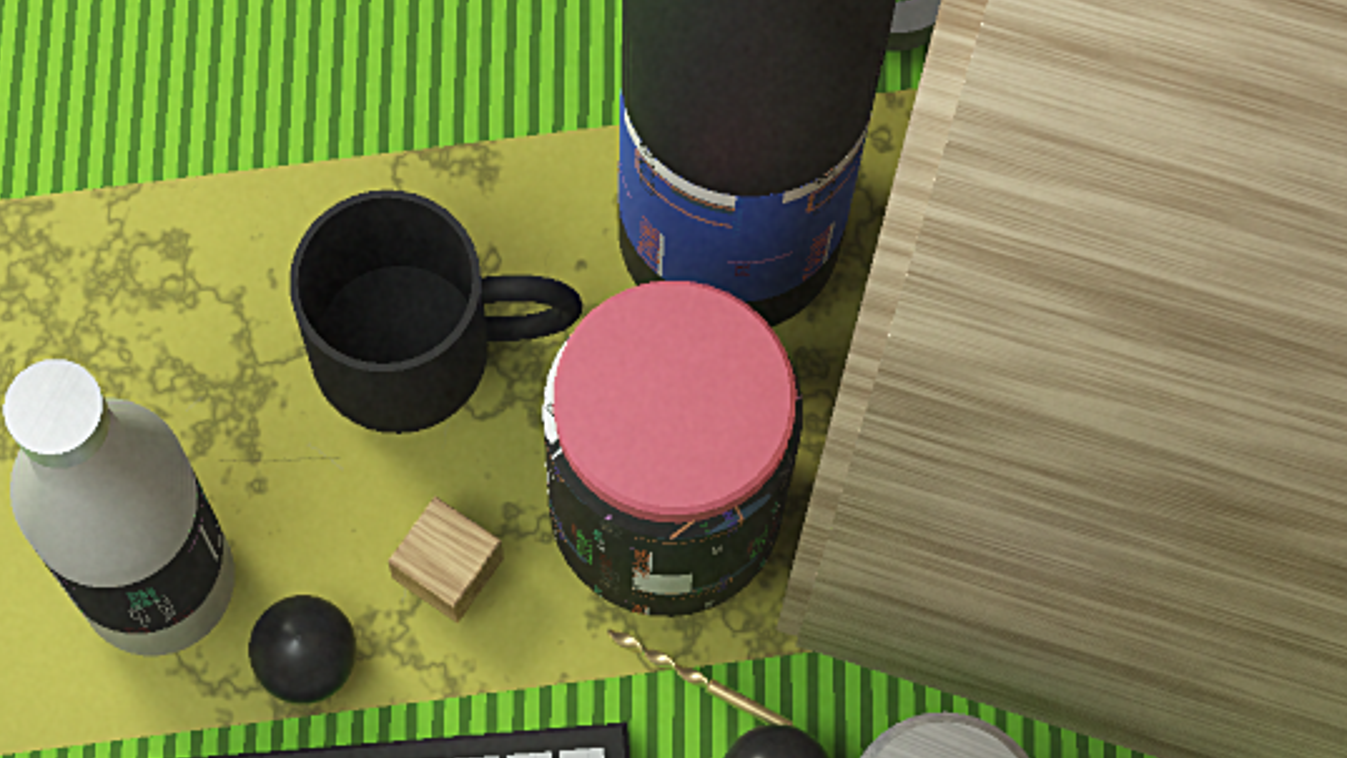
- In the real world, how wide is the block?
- 3.2 cm
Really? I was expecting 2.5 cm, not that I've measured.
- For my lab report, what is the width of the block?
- 3.2 cm
